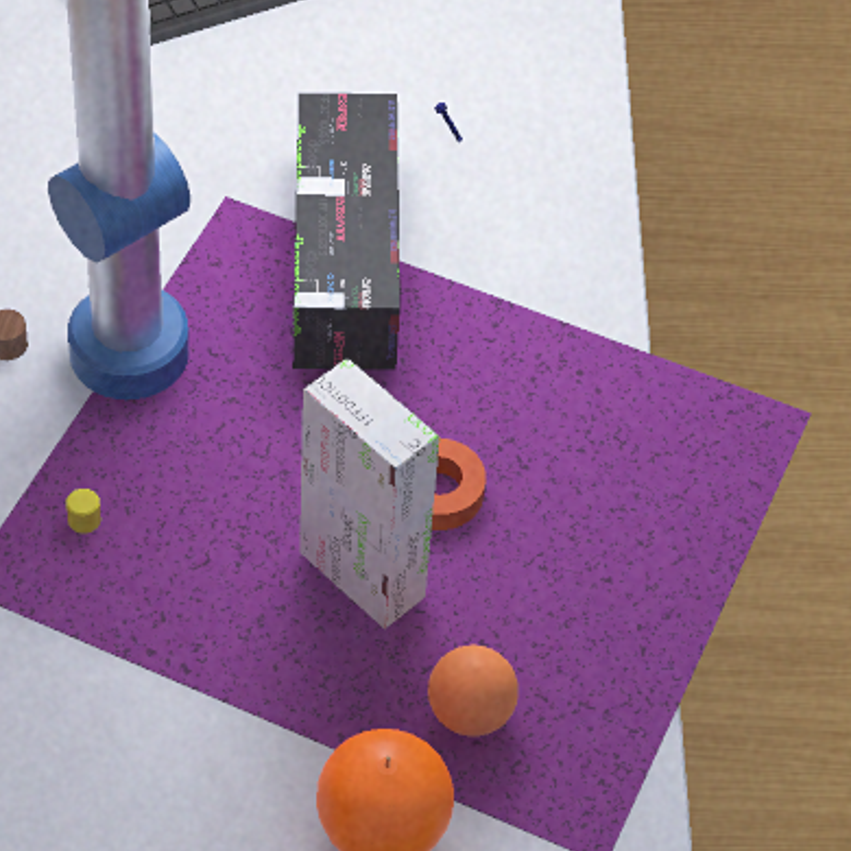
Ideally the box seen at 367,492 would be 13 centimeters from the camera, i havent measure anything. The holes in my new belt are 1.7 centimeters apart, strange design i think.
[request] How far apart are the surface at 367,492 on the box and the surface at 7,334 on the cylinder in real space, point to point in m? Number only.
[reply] 0.34
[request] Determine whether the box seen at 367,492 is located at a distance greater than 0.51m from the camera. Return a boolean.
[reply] true
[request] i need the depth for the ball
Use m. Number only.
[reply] 1.59
